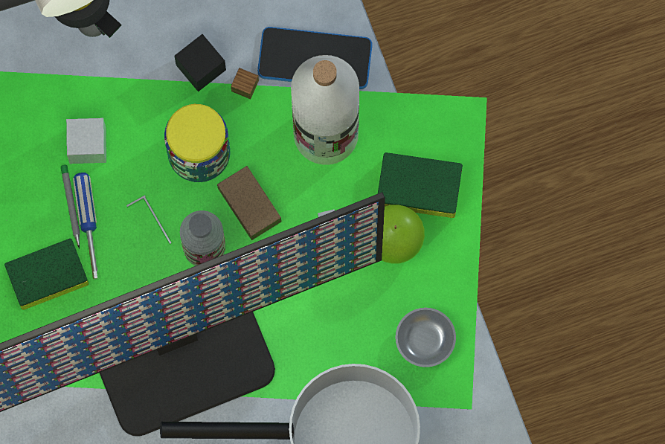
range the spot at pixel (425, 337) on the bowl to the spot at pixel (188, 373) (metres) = 0.3
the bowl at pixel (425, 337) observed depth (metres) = 4.6
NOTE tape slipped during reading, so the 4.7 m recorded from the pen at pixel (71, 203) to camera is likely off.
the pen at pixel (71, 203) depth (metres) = 4.6
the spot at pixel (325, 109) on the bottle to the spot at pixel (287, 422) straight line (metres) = 0.4
